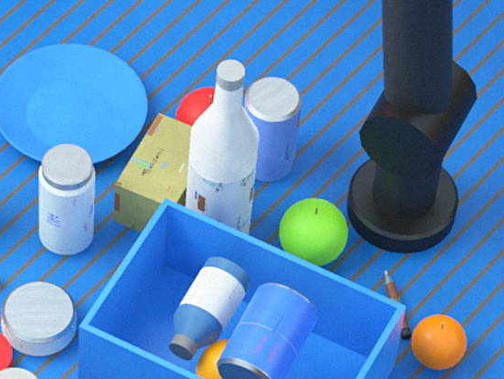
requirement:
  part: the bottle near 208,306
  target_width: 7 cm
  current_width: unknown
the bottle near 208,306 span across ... 5 cm
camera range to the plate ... 330 cm
